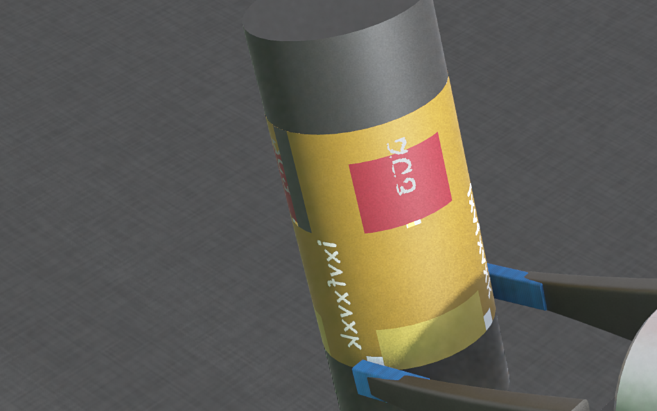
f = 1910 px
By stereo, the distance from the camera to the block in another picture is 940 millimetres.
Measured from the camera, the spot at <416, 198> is 760 millimetres away.
